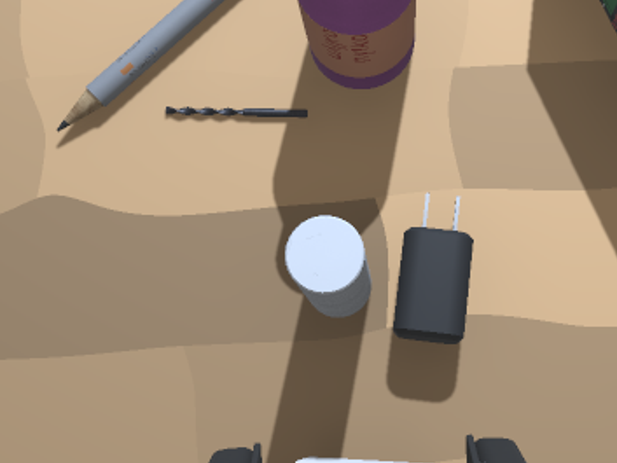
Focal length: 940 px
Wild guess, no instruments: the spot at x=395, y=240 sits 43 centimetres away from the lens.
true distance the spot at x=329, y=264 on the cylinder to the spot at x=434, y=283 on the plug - 6 centimetres
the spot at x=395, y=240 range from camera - 40 centimetres
